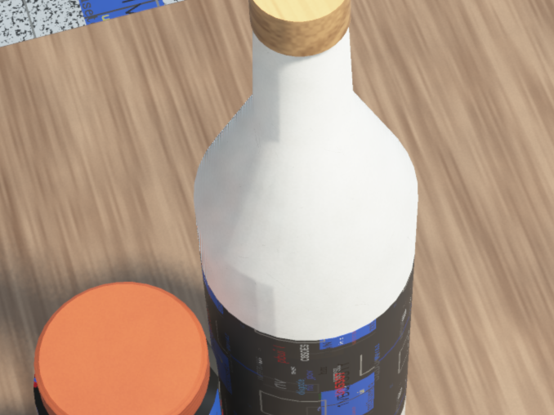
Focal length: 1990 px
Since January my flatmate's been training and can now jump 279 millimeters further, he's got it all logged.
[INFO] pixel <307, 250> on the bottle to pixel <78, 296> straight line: 97 millimeters
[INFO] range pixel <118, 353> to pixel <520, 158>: 279 millimeters
